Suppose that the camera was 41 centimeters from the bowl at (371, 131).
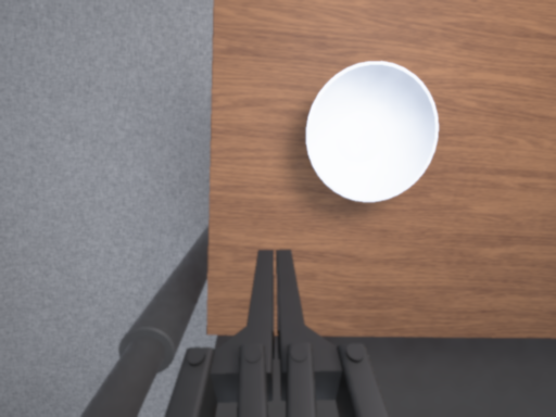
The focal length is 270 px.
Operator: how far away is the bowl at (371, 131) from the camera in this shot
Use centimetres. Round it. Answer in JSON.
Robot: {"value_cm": 41}
